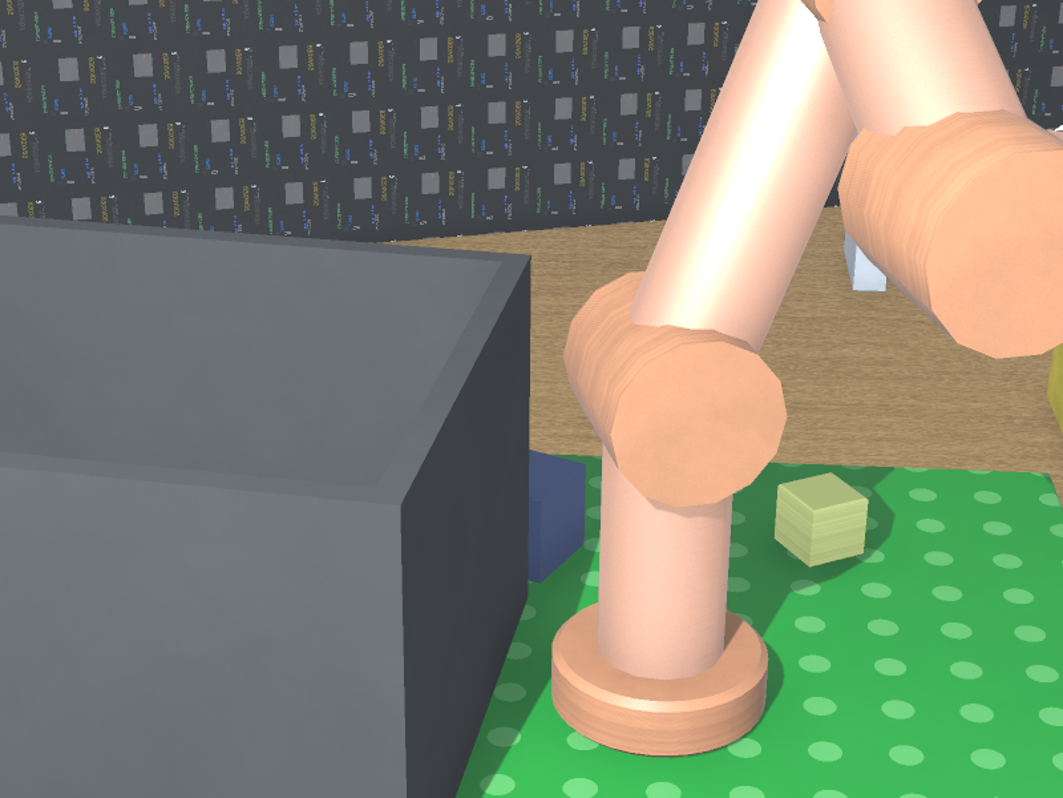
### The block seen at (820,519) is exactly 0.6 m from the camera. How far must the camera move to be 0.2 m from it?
0.4 m

